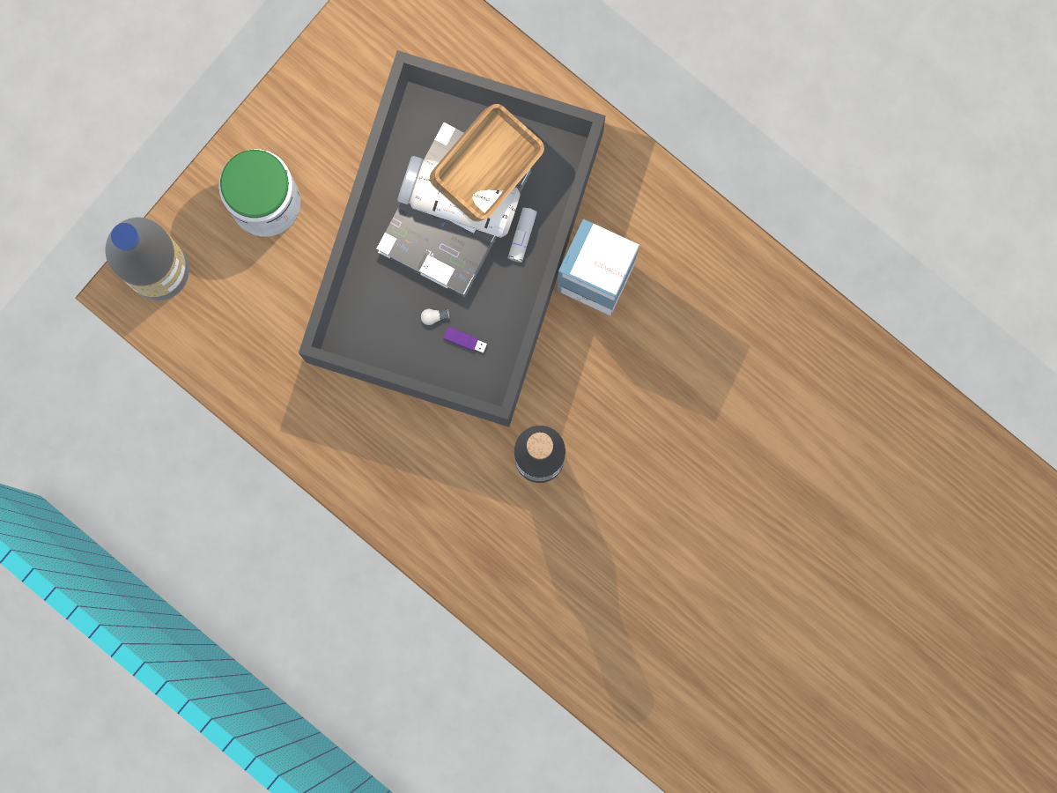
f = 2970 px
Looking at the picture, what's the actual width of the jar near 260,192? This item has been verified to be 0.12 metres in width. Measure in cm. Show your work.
Actual size = 12.0 cm, as given
So the width is 12.0 cm.
